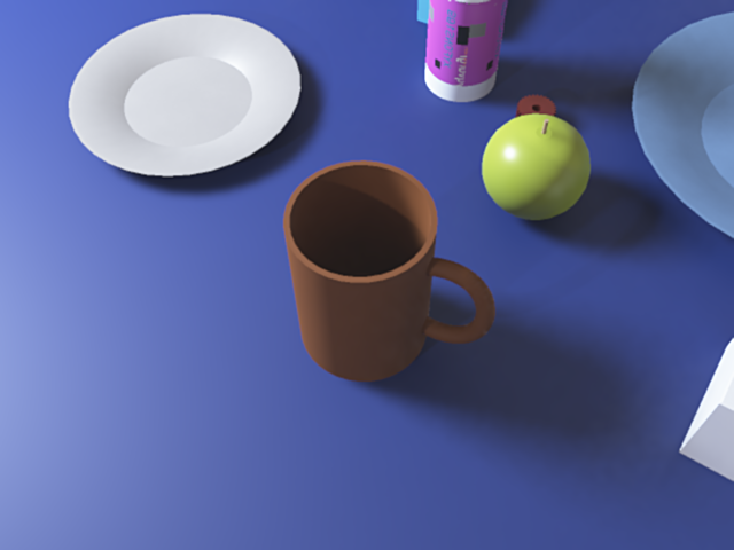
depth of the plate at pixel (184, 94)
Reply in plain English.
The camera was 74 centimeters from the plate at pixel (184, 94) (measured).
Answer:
In camera coordinates, the plate at pixel (184, 94) has a depth of 74 centimeters.
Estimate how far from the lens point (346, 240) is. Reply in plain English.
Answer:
Seen from the camera, point (346, 240) lies at a depth of 58.9 centimeters.
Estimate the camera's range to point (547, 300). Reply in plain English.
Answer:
The depth at point (547, 300) is 61.6 centimeters.
